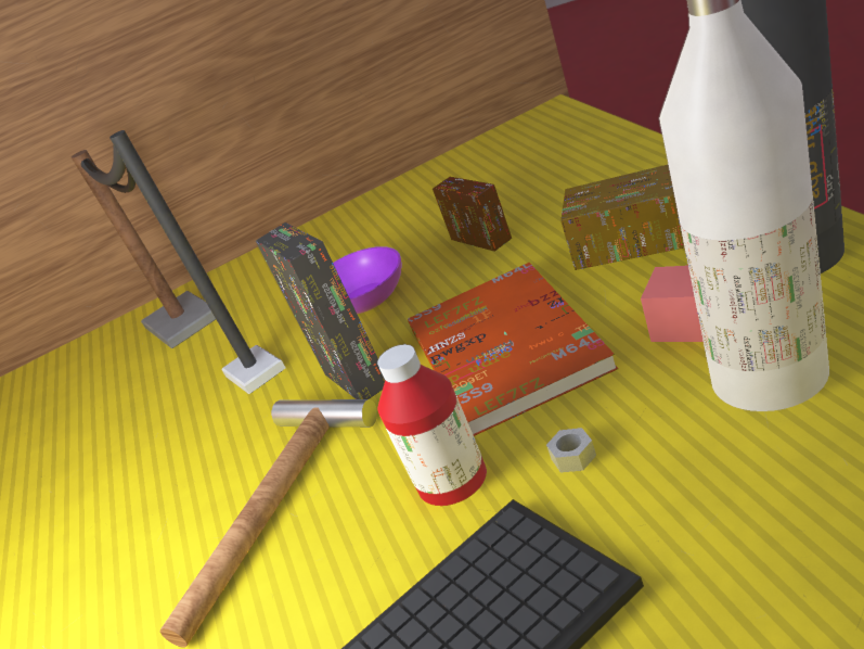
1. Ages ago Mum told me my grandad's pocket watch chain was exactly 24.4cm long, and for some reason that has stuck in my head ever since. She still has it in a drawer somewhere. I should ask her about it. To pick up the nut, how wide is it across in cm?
Approximately 3.4cm.
